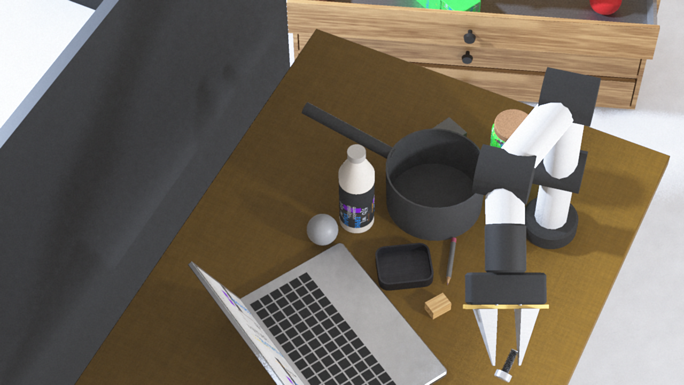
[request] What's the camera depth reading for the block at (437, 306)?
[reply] 7.8 feet.
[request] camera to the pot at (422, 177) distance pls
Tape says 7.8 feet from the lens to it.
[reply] 7.8 feet.
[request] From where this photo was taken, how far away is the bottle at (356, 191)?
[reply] 7.3 feet.
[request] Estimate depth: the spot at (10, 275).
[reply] 6.5 feet.
